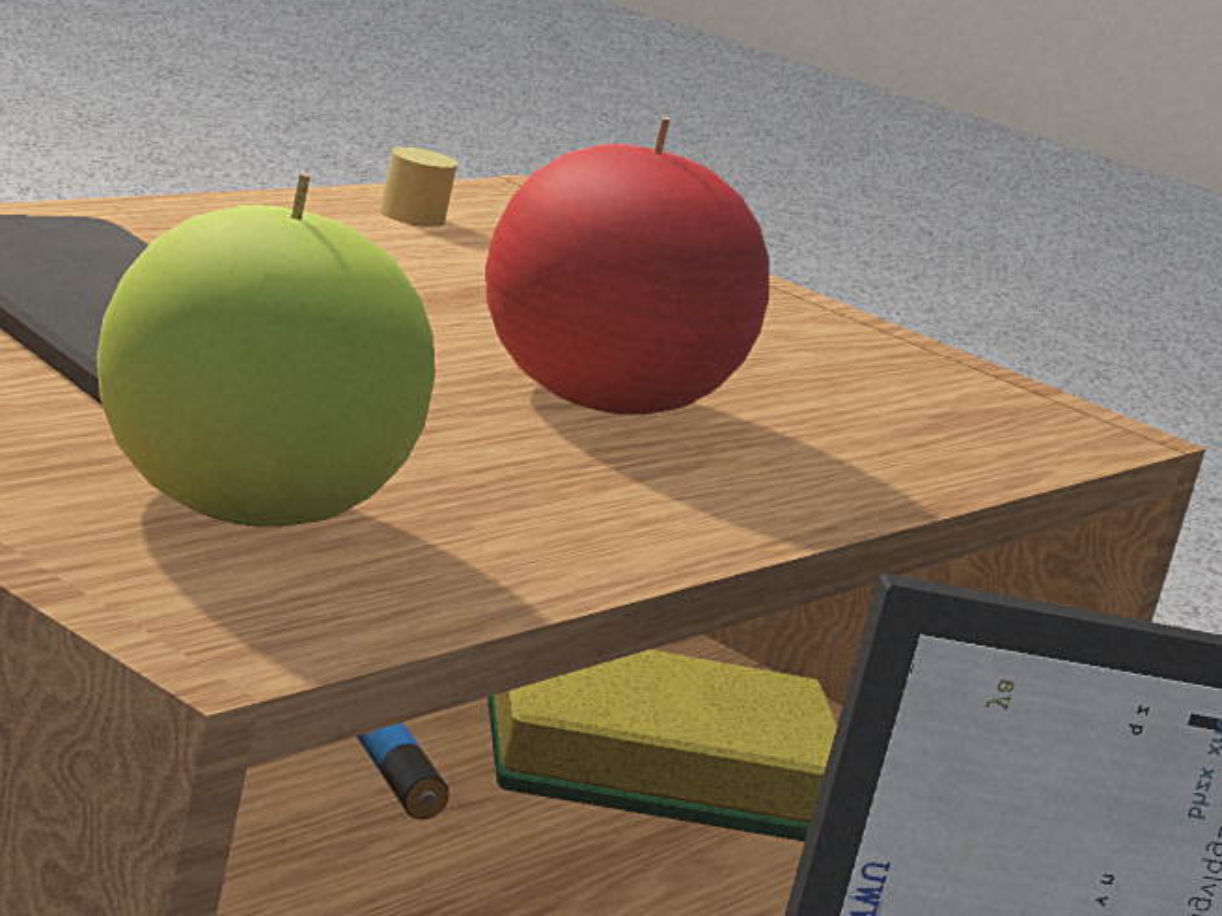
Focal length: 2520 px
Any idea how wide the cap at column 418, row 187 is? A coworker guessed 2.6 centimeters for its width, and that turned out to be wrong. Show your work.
Depth ~ 87.1 cm
Endpoints: (387, 181), (449, 193)
Size in pixels = sqrt((449 - 387)**2 + (193 - 181)**2) = 63 px
Actual size = depth * size in pixels / focal length = 87.1 * 63 / 2520 = 2.2 cm
